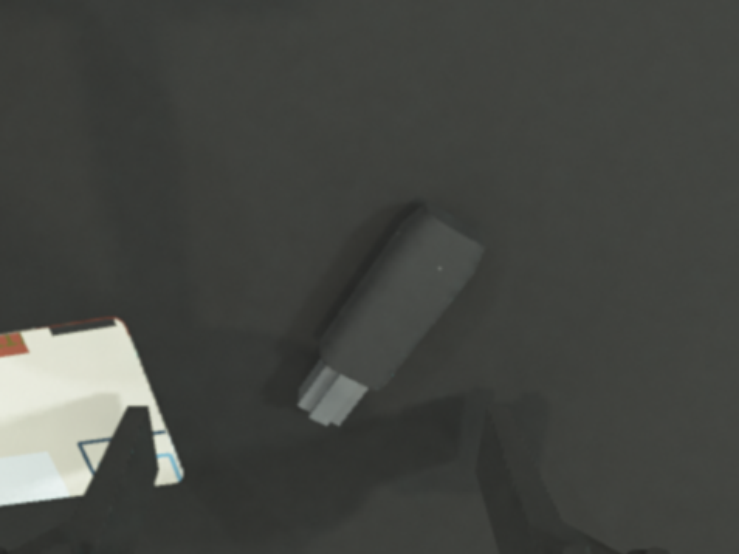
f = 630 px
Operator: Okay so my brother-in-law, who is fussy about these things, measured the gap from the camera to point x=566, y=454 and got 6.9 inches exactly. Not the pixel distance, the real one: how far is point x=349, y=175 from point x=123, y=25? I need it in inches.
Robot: 2.1 inches
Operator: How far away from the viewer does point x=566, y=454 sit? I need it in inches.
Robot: 6.9 inches
